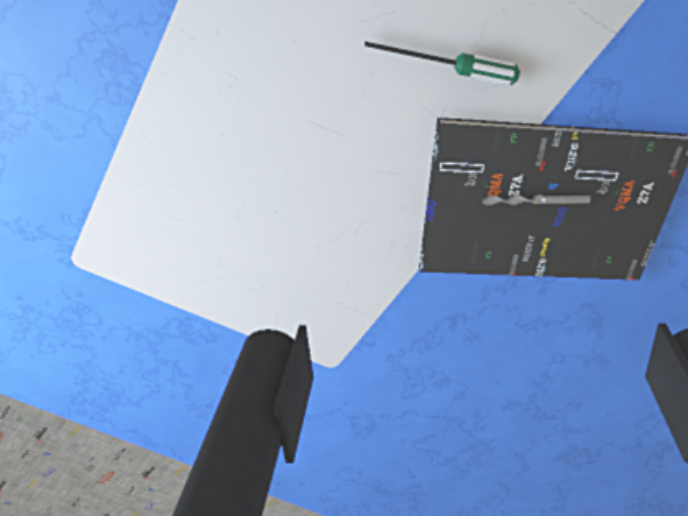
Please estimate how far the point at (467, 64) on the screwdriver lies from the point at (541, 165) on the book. About 90 mm apart.
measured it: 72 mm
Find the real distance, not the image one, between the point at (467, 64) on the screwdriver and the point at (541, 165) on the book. I get 72 mm.
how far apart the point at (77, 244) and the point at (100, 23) I get 132 mm.
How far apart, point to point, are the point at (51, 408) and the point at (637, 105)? Straight line: 444 mm.
